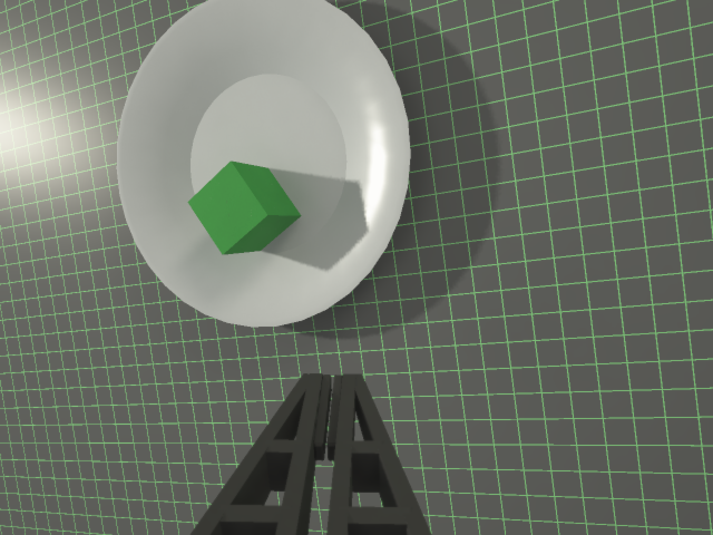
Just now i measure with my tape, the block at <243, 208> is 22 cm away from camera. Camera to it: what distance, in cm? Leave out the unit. 22
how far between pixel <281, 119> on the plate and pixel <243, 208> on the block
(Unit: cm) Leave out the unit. 5.3
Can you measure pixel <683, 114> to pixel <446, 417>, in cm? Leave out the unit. 15.3
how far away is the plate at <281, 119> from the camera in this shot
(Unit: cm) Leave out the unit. 24.6
